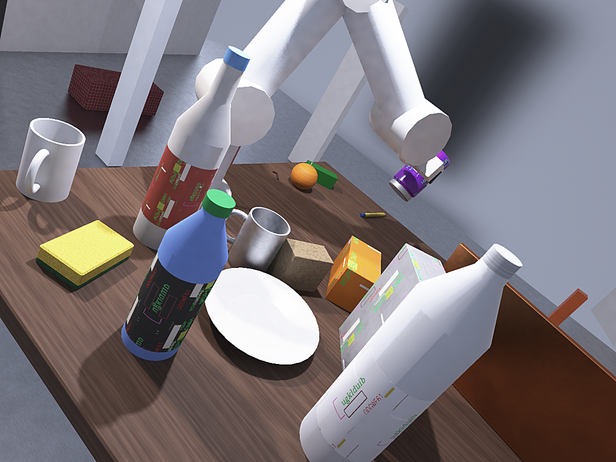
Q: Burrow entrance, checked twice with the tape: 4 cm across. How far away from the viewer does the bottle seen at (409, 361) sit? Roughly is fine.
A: 41 cm.
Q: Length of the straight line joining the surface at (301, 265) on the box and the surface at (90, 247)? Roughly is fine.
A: 31 cm.
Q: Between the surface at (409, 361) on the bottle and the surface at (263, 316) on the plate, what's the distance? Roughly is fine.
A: 28 cm.
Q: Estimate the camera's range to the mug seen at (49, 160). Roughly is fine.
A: 57 cm.
